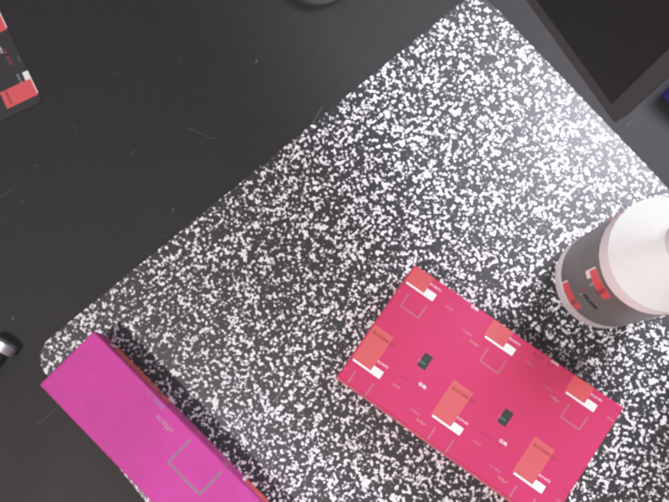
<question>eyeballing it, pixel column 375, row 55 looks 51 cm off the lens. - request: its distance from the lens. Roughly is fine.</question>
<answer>Approximately 64 cm.</answer>
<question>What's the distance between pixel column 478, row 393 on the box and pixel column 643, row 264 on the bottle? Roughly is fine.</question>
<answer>Close to 14 cm.</answer>
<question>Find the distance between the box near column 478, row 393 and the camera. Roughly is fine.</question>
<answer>Around 56 cm.</answer>
